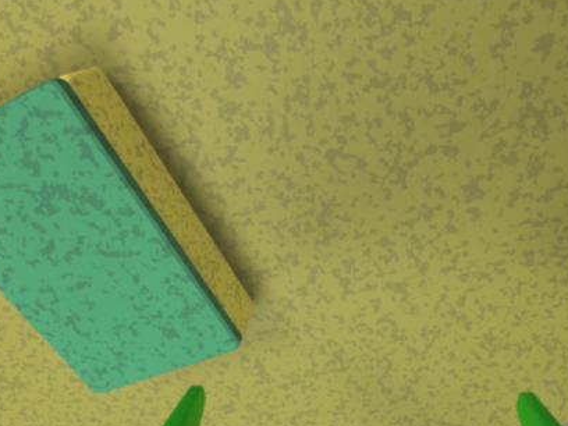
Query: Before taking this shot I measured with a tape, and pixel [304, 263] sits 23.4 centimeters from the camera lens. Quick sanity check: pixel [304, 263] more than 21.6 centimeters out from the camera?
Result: Yes.
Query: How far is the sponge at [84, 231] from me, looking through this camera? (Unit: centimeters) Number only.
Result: 20.5
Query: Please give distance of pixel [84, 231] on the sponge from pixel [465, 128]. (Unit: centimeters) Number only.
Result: 17.1
